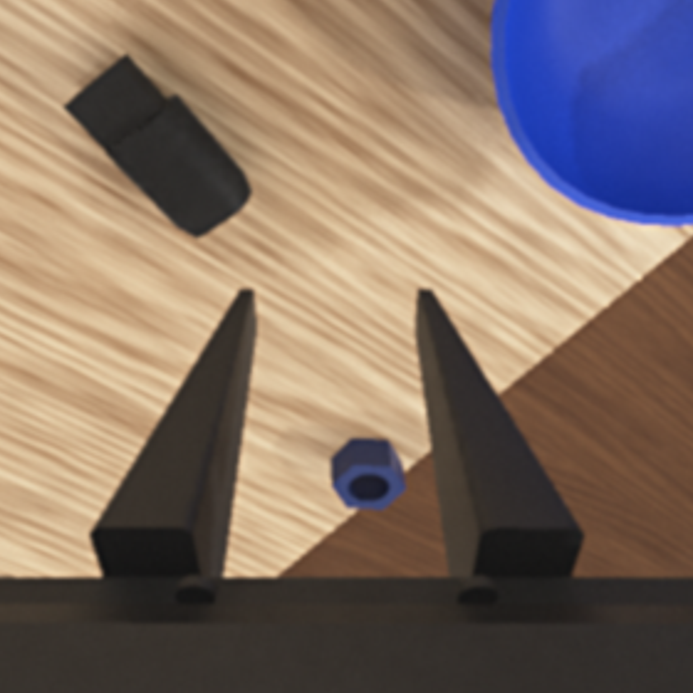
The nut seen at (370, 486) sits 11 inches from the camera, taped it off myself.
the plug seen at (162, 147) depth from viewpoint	6.4 inches
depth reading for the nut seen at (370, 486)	11 inches
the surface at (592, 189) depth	6.5 inches
